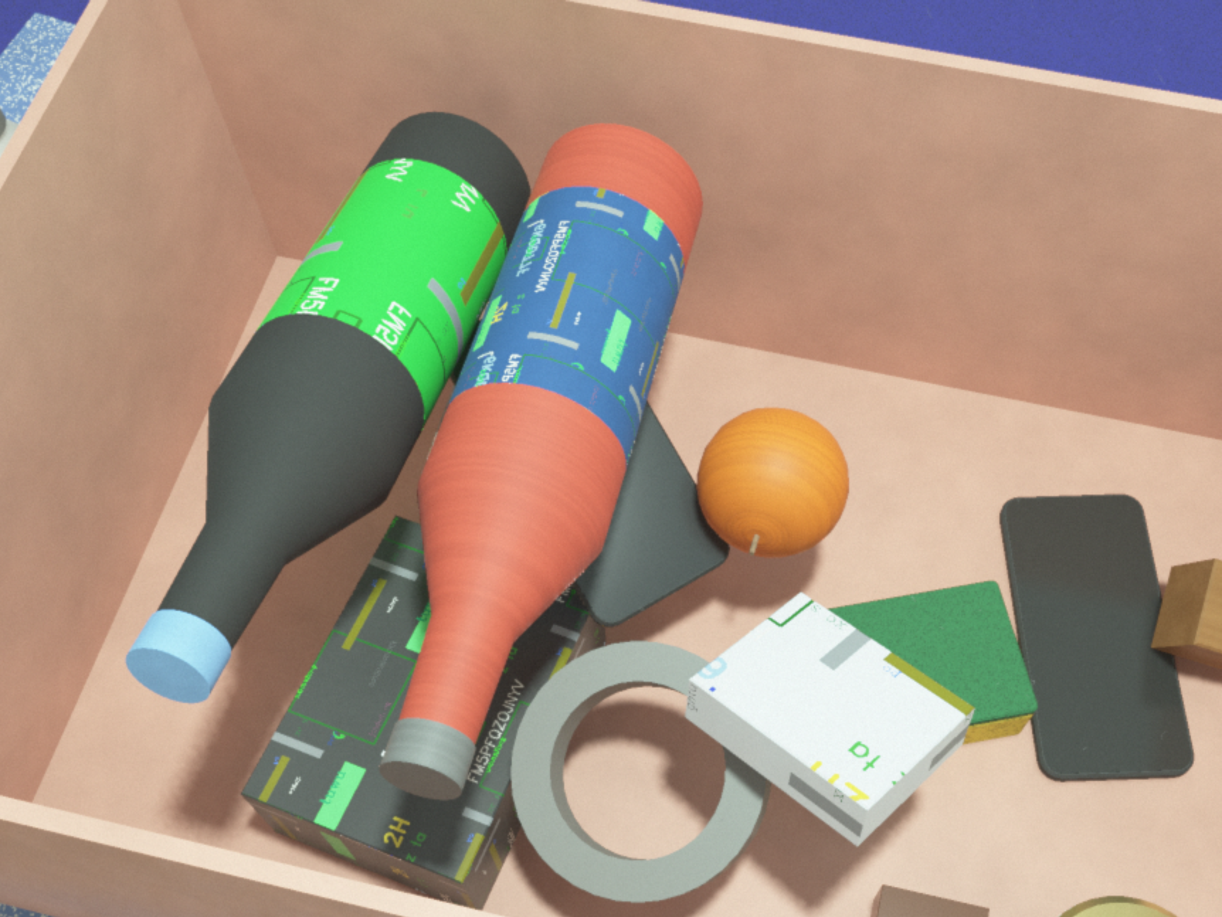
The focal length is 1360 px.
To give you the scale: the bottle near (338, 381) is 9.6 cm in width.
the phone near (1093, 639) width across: 9.5 cm
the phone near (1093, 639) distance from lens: 91.6 cm
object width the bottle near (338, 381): 9.6 cm
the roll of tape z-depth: 77.1 cm
